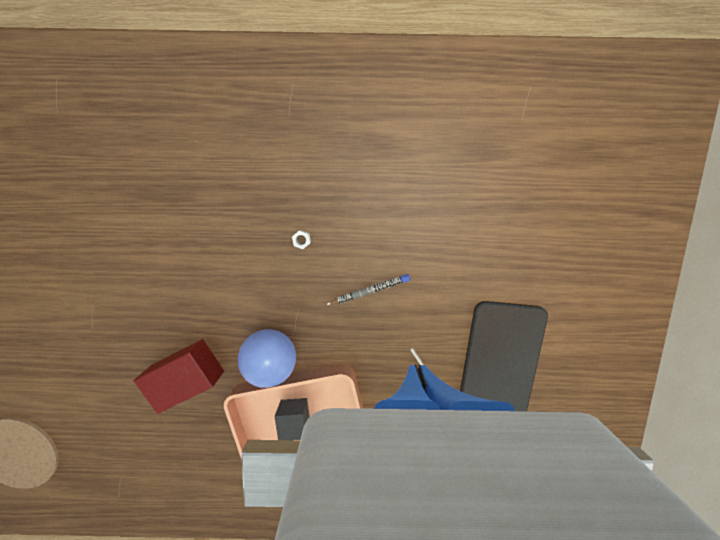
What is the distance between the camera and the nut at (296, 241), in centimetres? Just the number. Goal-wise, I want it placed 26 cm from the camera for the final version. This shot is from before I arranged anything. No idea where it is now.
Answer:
36.1
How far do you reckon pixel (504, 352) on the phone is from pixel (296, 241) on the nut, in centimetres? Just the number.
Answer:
24.6
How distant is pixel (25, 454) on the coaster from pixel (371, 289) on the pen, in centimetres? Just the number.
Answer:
44.9
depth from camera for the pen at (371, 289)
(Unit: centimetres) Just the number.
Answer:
37.1
